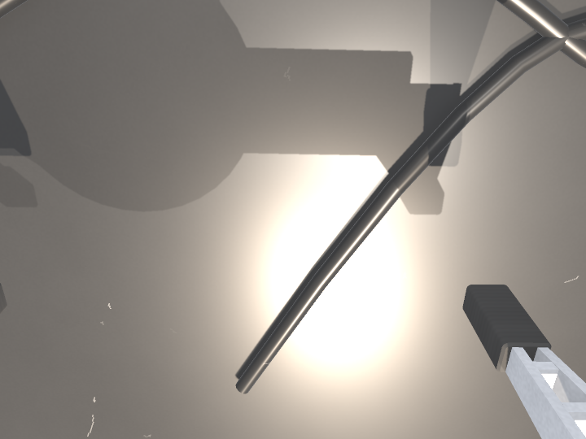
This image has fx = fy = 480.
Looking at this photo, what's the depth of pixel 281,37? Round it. about 12 cm
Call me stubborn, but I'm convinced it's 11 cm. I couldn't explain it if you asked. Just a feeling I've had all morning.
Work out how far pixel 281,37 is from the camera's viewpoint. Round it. about 12 cm
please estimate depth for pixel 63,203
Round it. about 14 cm
